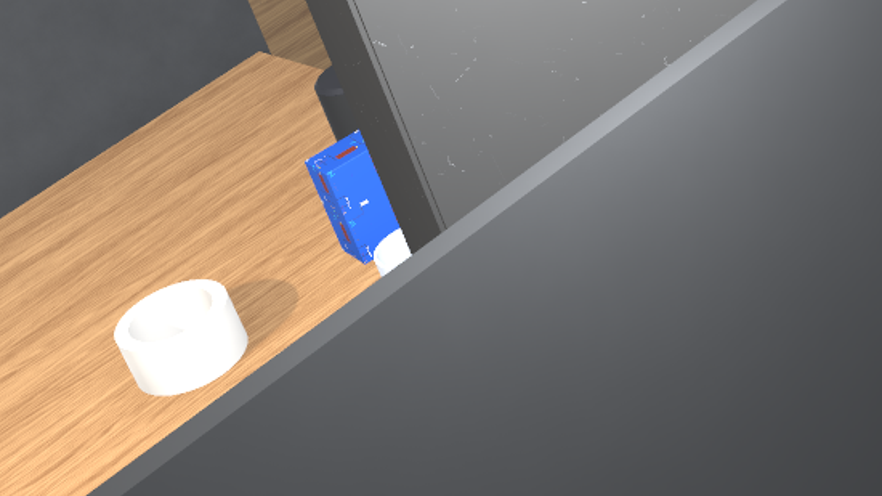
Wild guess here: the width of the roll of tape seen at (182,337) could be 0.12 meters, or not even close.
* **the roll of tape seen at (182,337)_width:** 0.1 meters
